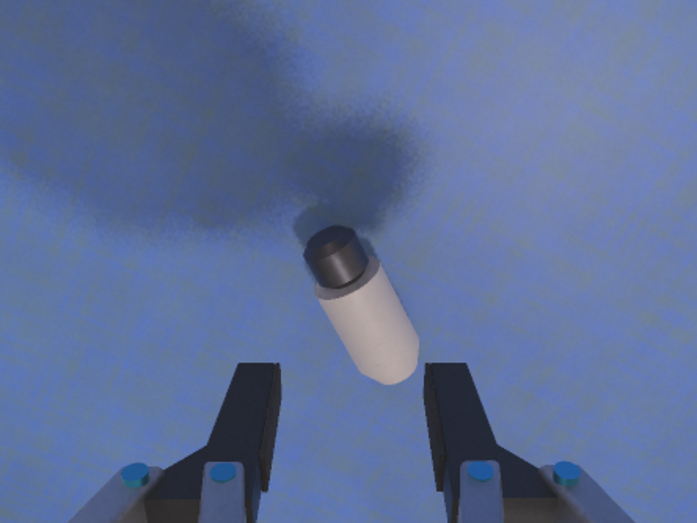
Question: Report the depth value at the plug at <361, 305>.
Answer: about 19.2 cm

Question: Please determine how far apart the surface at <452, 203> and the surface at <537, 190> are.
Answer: about 2.4 cm

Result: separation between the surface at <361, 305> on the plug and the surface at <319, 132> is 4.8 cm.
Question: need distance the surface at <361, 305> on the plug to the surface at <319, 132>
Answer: 4.8 cm

